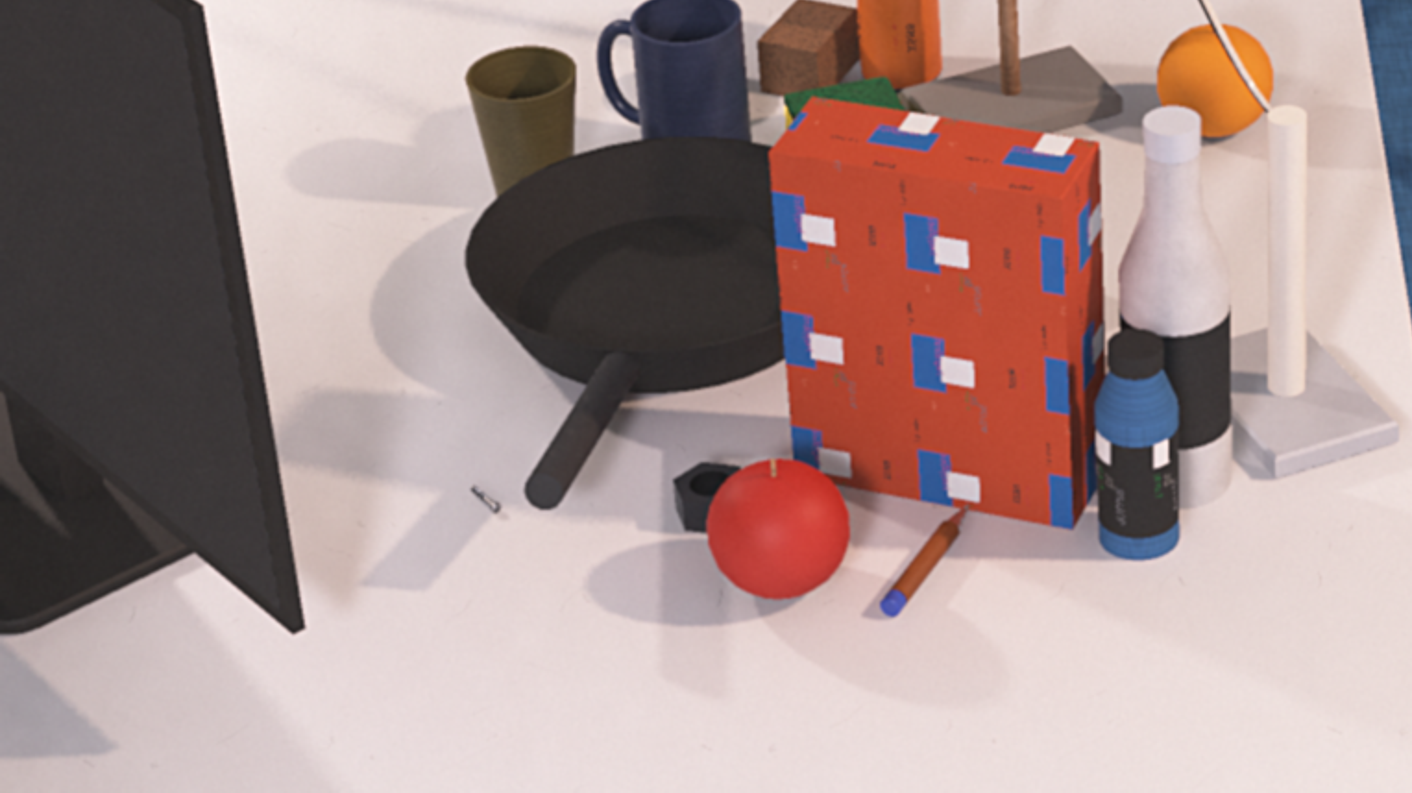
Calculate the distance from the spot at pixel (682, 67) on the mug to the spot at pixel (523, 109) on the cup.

~0.1 metres

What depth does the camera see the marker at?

~2.22 metres

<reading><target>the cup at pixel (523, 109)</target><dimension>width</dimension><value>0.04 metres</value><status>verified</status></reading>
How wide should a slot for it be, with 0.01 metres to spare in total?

0.05 metres

